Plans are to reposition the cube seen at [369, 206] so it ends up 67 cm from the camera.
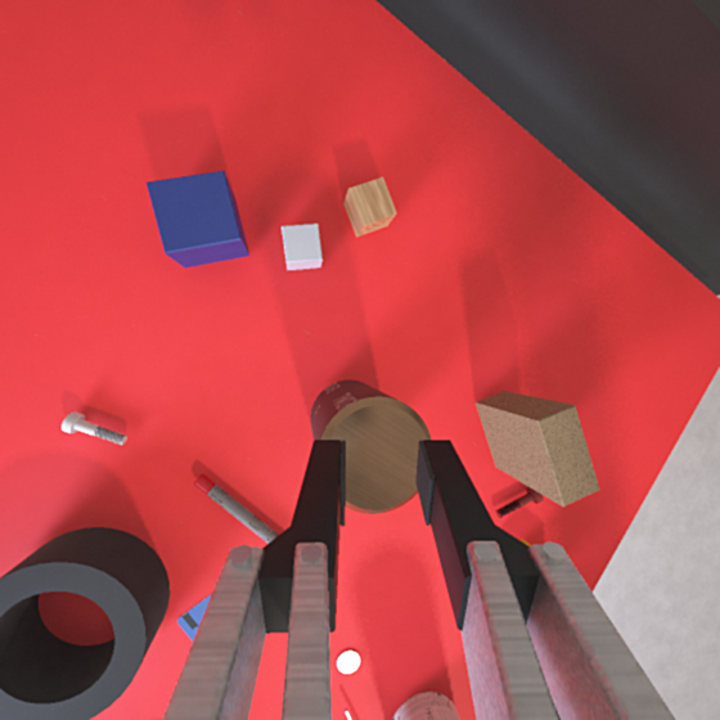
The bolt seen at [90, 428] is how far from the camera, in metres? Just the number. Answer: 0.271
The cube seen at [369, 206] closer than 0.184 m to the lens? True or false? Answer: false
